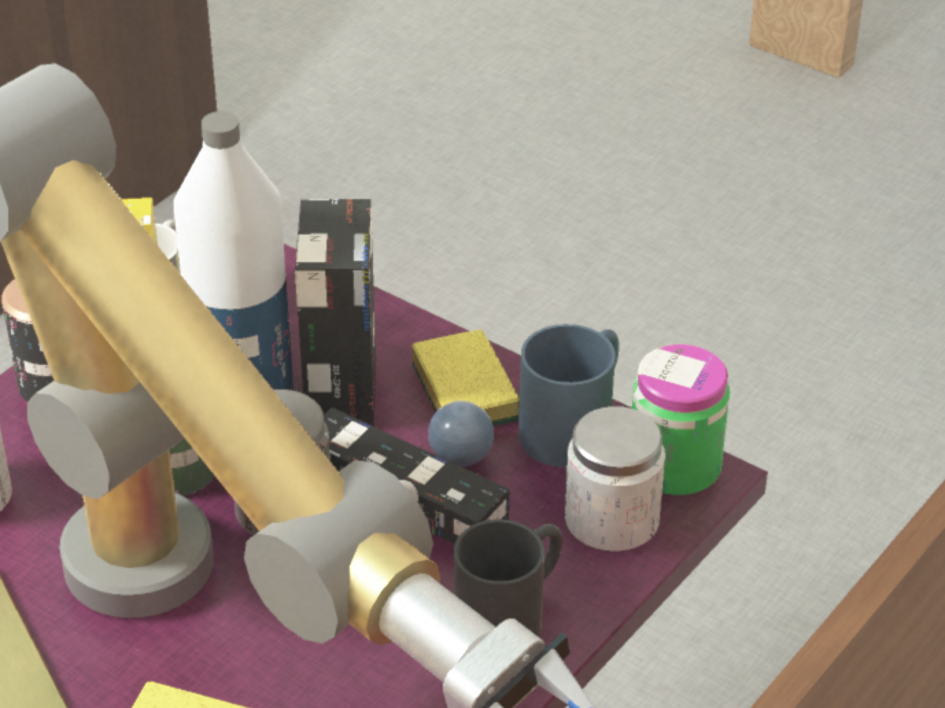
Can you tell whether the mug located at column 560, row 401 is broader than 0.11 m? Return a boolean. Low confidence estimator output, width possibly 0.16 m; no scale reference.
False.

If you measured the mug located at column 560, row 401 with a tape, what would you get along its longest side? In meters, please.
Roughly 0.12 m.

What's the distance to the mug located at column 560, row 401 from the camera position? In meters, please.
Roughly 1.79 m.

